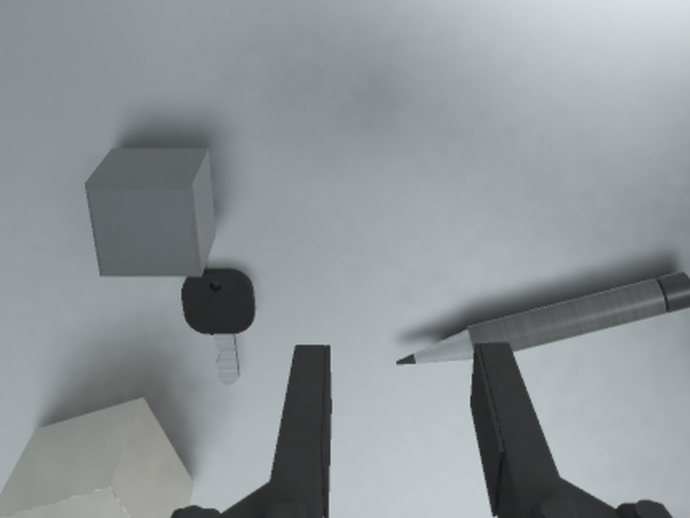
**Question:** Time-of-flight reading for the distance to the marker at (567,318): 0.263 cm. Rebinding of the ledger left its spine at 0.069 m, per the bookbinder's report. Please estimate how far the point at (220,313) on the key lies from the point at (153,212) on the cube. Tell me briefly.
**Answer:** approx 0.058 m

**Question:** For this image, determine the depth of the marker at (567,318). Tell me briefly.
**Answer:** 0.263 cm can't be right. It looks like about 0.263 m.

